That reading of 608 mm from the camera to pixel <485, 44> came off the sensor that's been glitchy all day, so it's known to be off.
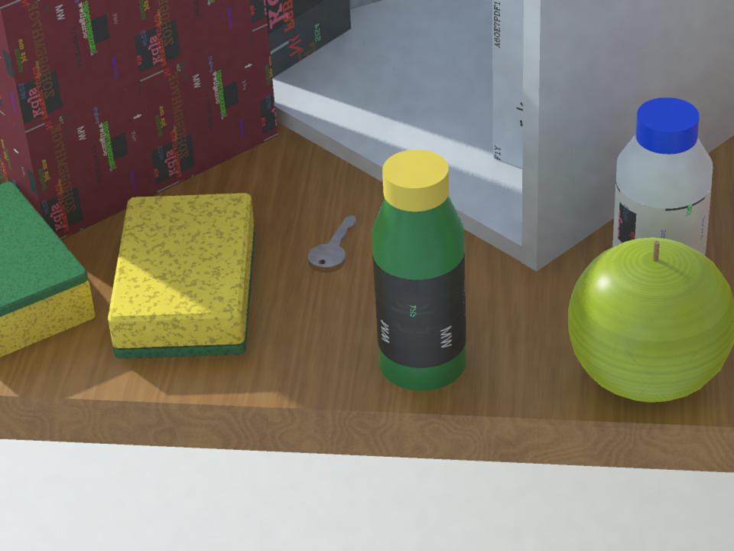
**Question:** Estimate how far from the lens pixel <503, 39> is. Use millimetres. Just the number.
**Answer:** 960

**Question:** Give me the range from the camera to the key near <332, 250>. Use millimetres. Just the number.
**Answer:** 967

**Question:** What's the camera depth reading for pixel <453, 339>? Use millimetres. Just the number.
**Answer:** 872

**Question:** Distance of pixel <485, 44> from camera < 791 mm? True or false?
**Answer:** False

